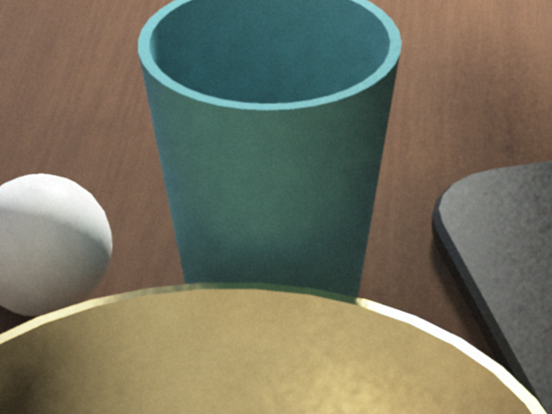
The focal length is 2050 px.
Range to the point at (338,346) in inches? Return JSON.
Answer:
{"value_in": 20.9}
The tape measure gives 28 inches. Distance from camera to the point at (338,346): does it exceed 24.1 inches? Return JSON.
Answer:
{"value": true}
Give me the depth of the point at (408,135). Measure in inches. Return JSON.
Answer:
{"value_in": 35}
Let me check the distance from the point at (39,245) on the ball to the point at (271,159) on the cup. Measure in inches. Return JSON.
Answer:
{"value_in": 3.9}
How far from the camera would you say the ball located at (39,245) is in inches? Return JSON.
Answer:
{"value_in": 29.5}
